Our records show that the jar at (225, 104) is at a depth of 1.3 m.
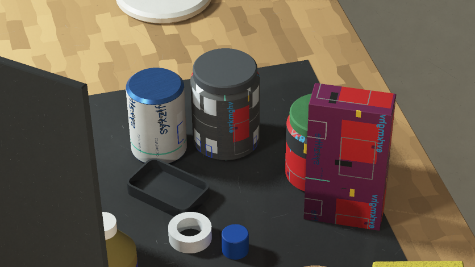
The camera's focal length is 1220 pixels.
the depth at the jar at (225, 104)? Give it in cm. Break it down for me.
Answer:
Depth = 130.0 cm (from the question)
Answer: 130.0 cm
